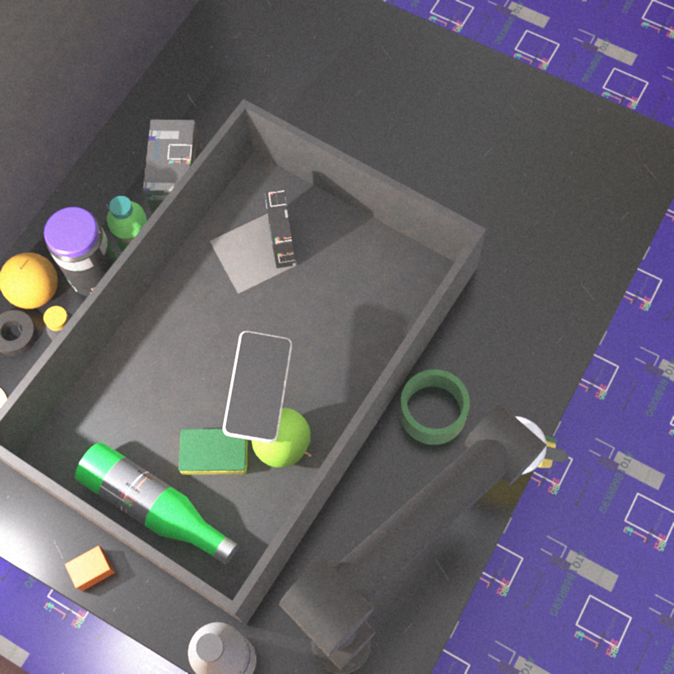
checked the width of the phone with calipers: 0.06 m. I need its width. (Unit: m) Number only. 0.06
